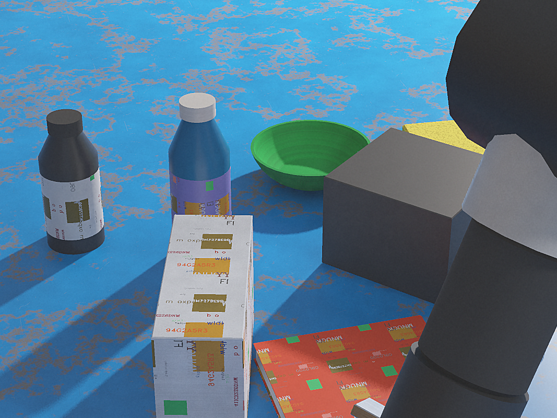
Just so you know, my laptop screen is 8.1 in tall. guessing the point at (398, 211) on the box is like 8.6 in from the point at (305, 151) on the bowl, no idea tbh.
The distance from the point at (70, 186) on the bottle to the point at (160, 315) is 10 in.
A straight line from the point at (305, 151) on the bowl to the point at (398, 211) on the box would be 10 in long.
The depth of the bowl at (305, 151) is 48.3 in.
